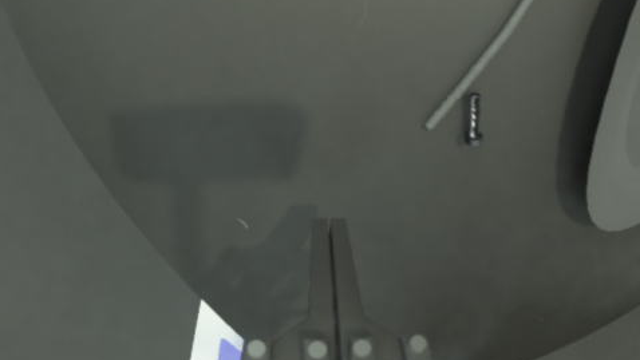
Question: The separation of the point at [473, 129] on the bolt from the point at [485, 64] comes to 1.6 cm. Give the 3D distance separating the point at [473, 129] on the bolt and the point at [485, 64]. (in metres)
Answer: 0.016

